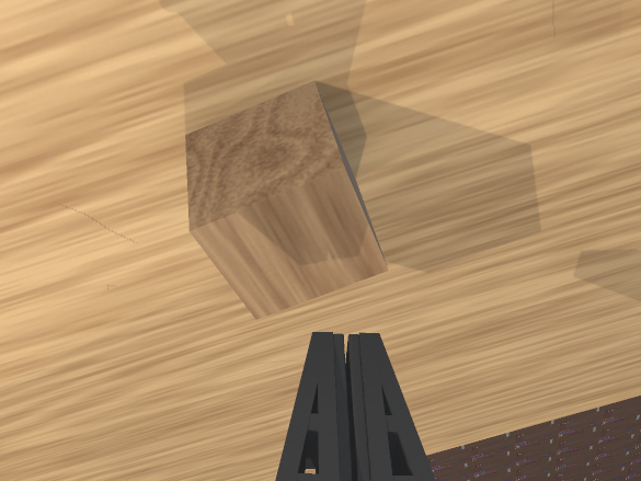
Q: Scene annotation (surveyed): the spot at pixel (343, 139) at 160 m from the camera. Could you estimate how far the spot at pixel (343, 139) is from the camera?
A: 160 m can't be right. It looks like about 160 mm.
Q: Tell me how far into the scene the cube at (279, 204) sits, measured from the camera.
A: Its depth is about 125 mm.
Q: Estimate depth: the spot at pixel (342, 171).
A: Somewhere near 122 mm.
